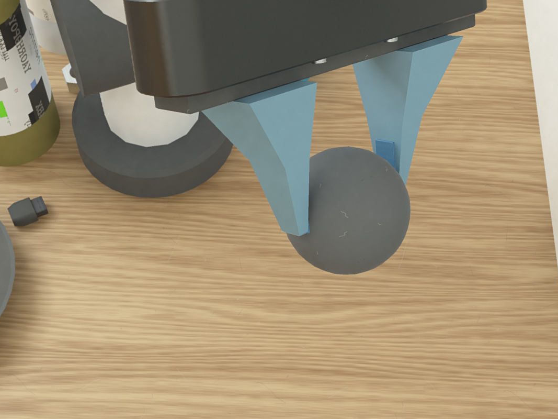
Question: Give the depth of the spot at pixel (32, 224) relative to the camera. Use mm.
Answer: 783

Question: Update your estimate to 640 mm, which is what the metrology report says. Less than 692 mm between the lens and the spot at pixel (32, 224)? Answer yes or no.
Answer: Yes.

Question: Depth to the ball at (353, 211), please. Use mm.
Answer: 267

